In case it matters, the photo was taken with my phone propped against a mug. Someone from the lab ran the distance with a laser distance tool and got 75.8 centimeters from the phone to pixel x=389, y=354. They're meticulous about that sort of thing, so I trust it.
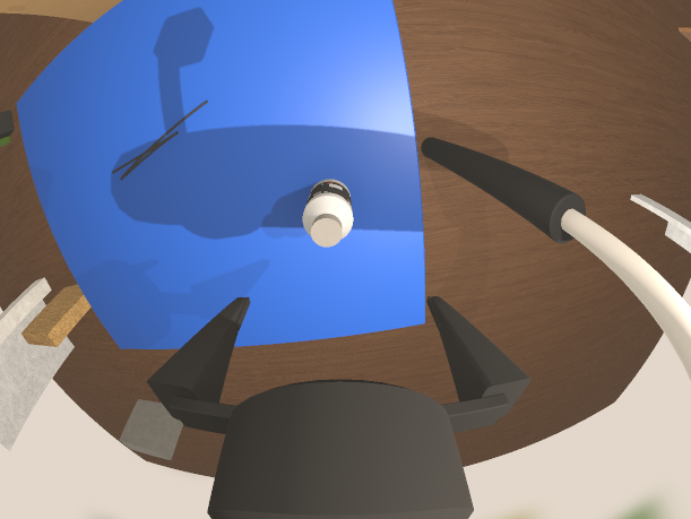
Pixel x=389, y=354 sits 75.8 centimeters from the camera.
